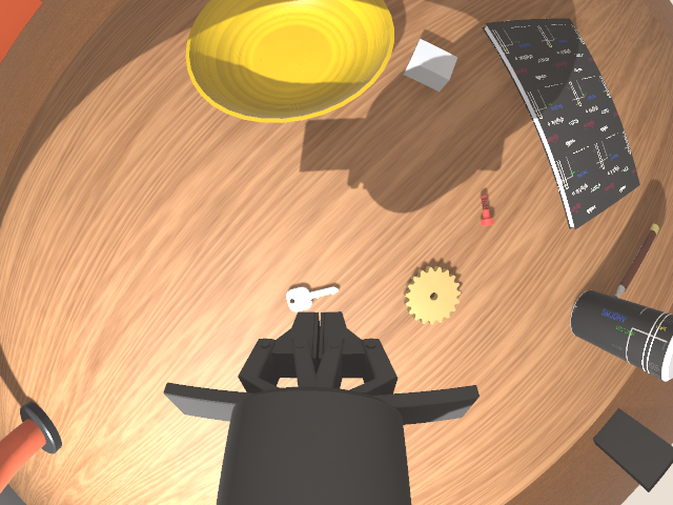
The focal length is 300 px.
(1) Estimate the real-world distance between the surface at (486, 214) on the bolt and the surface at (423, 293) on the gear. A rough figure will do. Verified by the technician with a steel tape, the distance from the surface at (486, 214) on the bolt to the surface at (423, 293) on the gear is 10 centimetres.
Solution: 10 centimetres
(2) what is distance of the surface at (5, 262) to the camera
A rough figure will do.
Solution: ~27 centimetres
